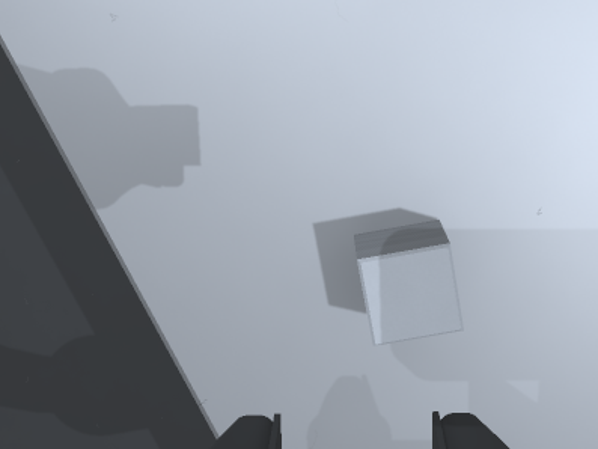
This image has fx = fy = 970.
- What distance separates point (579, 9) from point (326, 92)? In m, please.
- 0.08 metres.
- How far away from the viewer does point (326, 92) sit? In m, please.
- 0.295 metres.
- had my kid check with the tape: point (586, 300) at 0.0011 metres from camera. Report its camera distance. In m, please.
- That 0.0011 metres doesn't fit this picture. I'd estimate 0.312 metres.
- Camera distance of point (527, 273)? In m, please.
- 0.309 metres.
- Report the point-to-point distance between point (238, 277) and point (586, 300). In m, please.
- 0.112 metres.
